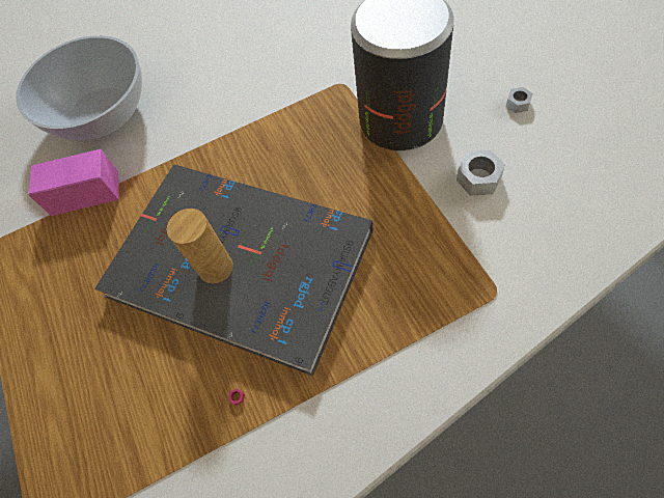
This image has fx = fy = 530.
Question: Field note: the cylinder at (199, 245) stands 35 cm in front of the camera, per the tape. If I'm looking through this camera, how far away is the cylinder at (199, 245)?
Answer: The cylinder at (199, 245) is at a depth of 35 cm.

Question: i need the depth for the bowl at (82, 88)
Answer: The bowl at (82, 88) has a depth from the camera of 52.8 cm.

